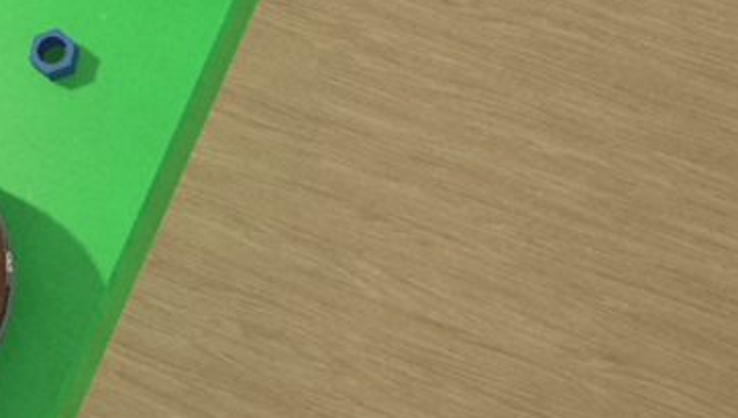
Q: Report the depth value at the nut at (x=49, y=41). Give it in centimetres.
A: 22.7 centimeters from the camera.
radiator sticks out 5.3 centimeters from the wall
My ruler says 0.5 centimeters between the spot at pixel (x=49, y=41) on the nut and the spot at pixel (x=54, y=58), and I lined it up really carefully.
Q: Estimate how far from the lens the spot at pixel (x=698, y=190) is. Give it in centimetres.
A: The camera is 123.6 centimeters from the spot at pixel (x=698, y=190).
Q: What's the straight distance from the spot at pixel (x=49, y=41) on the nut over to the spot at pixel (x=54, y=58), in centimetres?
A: The answer is 0.5 centimeters.
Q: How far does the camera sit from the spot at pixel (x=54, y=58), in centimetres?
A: 22.2 centimeters from the camera.
